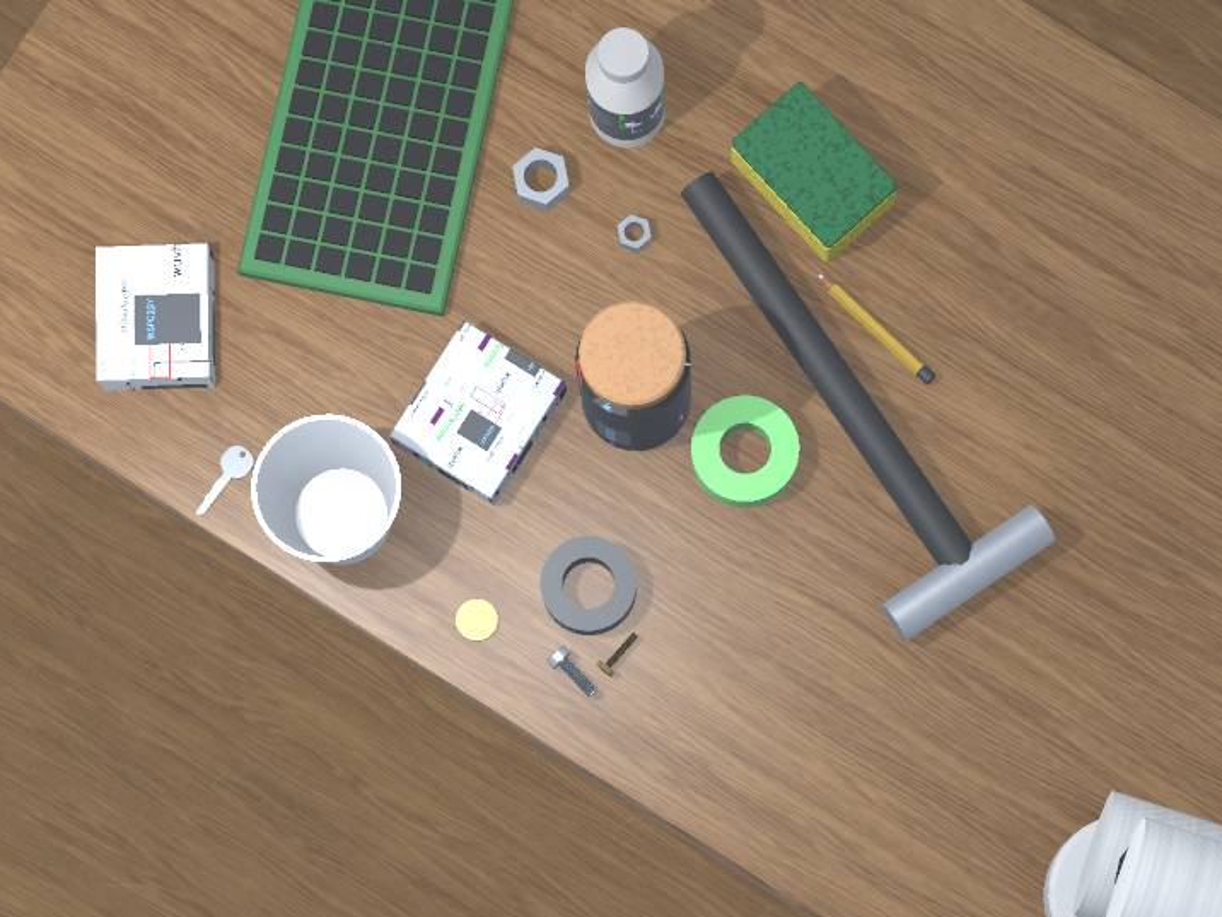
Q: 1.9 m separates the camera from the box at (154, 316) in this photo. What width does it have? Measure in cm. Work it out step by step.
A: Distance = 190.0 cm (your figure)
Opposite edges: (96, 316), (214, 316)
Size in pixels = 214 - 96 = 118 px
Focal length: about 3300 px
Actual size = distance * size in pixels / focal length = 190.0 * 118 / 3300 = 6.8 cm
